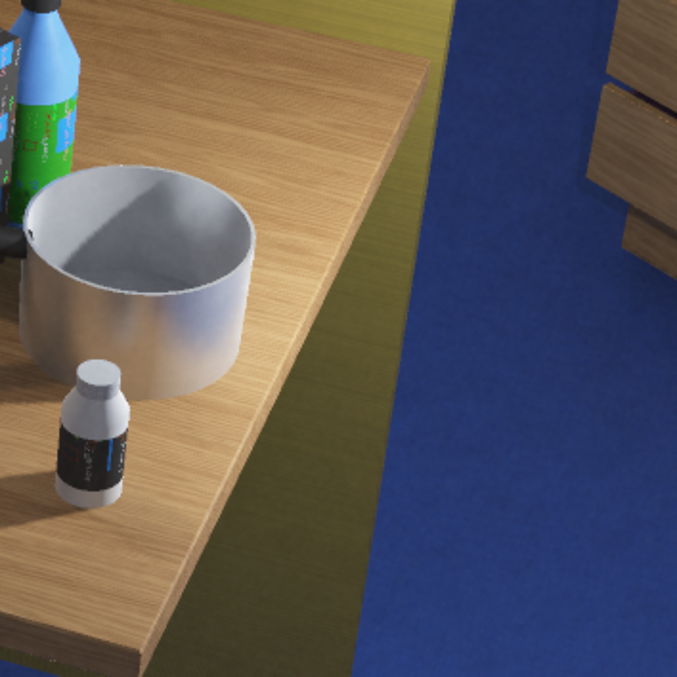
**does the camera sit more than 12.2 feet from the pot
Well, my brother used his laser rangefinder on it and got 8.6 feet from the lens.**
No

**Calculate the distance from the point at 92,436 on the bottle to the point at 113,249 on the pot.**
1 foot

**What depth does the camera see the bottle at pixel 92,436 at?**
7.7 feet

